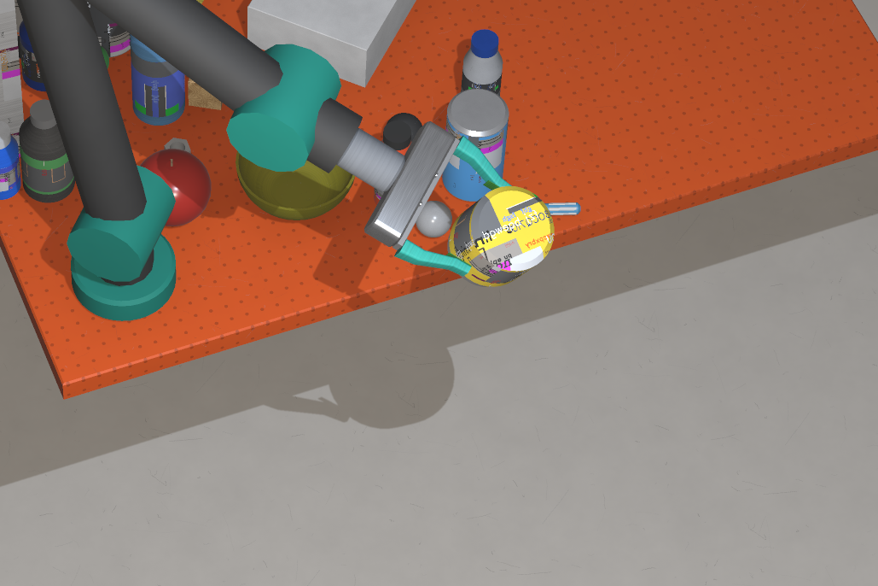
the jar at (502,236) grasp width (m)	0.1
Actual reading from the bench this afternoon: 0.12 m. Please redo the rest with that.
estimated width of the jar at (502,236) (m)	0.12
